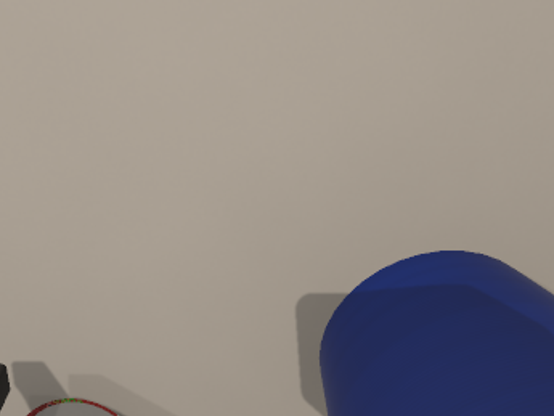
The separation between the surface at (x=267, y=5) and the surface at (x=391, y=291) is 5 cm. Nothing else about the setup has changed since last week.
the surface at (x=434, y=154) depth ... 9 cm
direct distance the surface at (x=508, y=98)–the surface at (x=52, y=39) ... 7 cm
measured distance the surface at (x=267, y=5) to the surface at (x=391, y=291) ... 5 cm
